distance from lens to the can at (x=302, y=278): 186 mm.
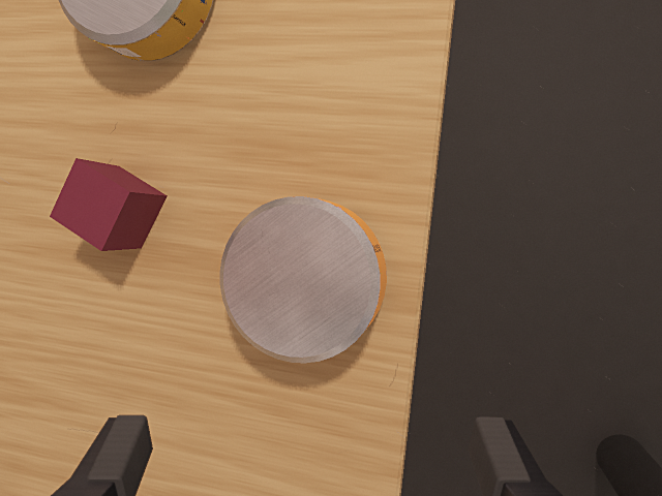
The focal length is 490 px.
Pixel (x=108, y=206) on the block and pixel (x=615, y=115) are 753 mm apart.
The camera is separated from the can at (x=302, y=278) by 186 mm.
